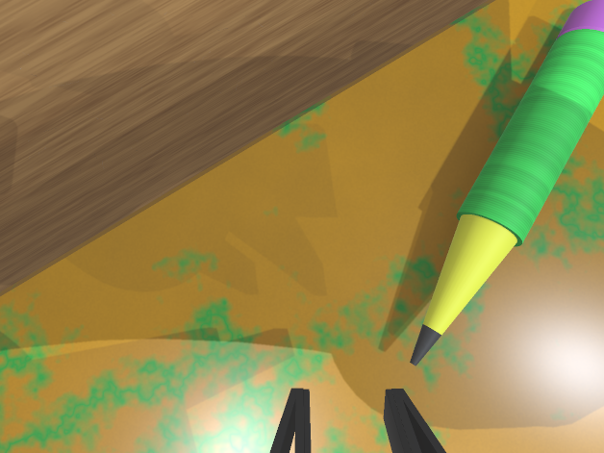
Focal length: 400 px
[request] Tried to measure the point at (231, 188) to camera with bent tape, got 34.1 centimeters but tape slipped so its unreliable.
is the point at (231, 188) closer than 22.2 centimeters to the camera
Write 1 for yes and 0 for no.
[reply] 1
